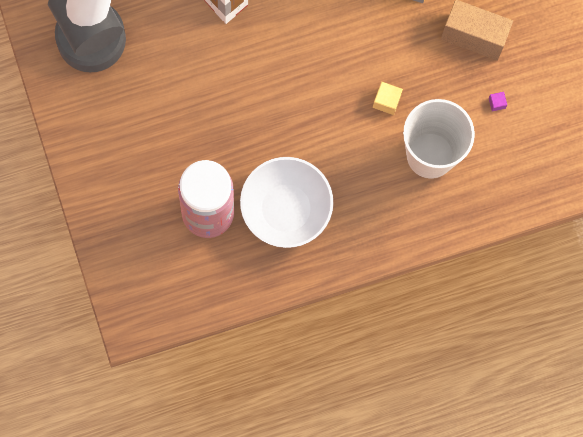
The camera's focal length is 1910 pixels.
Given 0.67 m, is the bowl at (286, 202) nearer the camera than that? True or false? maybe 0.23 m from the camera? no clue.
false

